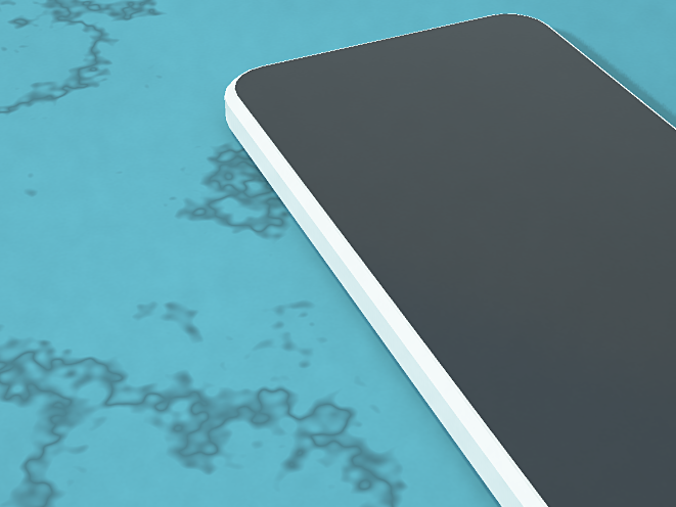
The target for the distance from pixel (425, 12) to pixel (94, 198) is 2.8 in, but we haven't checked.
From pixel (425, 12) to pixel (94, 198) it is 3.7 in.
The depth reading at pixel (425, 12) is 11.3 in.
